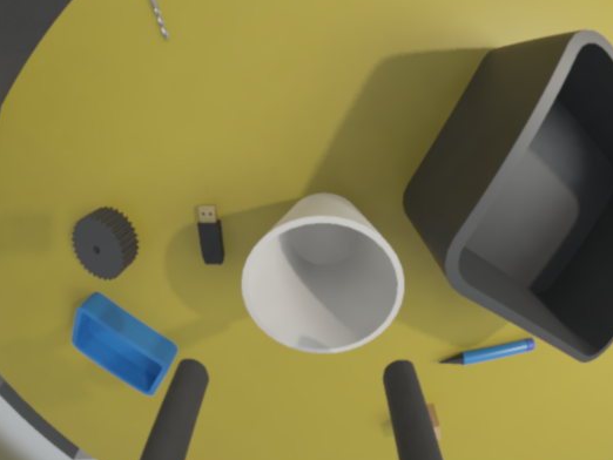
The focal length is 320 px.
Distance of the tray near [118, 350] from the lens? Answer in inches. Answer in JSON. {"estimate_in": 11}
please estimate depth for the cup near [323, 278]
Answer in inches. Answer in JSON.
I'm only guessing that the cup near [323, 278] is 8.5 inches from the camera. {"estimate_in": 8.3}
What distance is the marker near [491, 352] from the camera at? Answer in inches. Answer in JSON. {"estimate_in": 9.5}
